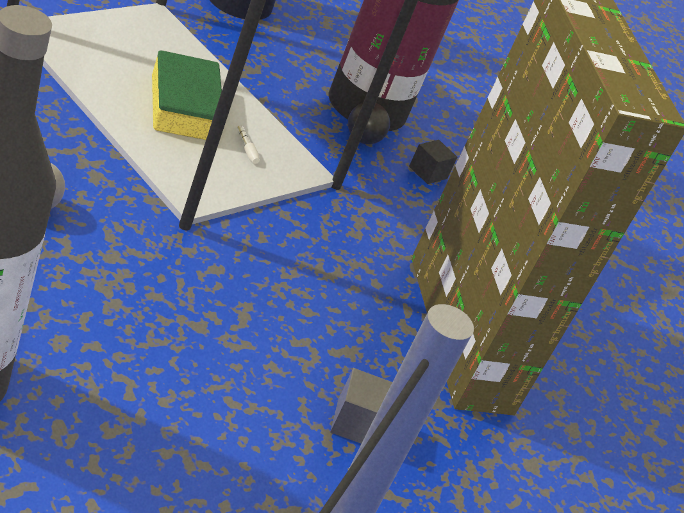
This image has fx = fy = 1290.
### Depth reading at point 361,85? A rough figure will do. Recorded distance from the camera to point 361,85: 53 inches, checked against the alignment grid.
53 inches.

